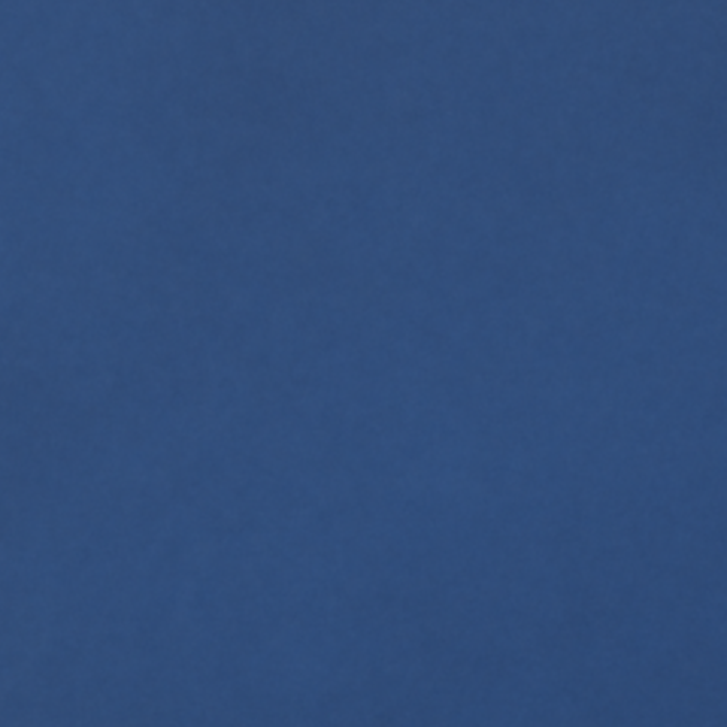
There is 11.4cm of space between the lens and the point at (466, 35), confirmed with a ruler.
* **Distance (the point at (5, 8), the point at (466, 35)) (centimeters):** 3
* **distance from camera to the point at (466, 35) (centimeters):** 11.4
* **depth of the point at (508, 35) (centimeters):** 11.4
